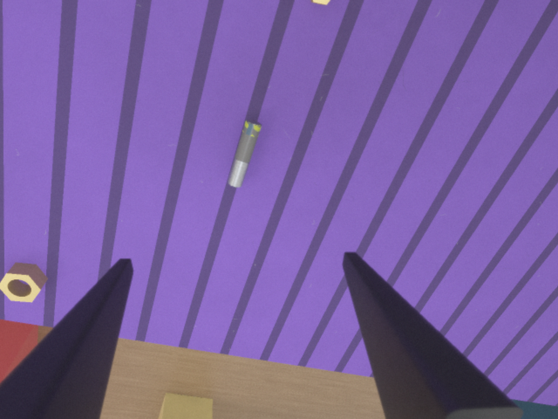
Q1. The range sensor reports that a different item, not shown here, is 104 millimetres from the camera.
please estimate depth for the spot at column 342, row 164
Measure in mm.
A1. 261 millimetres

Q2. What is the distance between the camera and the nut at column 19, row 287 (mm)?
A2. 266 millimetres

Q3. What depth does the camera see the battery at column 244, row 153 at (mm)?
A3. 236 millimetres

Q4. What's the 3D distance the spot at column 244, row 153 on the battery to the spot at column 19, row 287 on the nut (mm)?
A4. 202 millimetres

